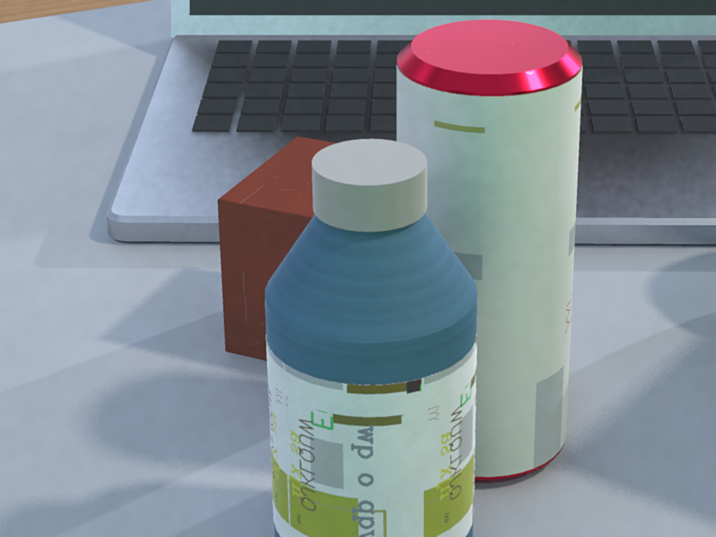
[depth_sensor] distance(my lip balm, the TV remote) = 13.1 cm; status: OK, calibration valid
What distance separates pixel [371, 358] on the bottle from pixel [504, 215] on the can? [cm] 7.3
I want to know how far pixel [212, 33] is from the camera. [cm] 90
